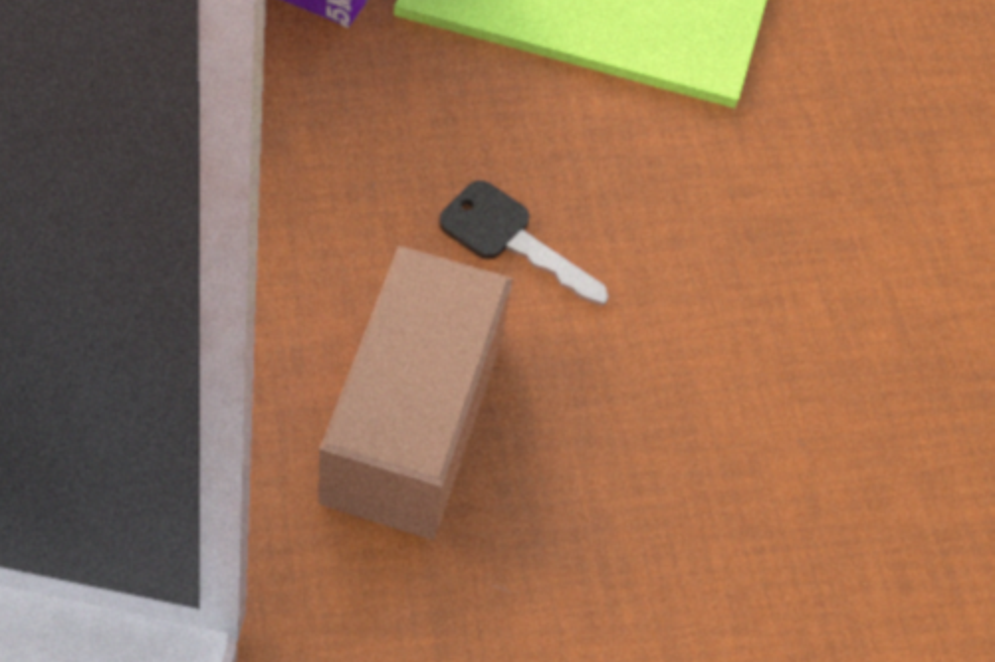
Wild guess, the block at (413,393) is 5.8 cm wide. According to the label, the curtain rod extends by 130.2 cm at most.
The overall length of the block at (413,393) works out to 6.8 cm.
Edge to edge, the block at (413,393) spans 3.2 cm.
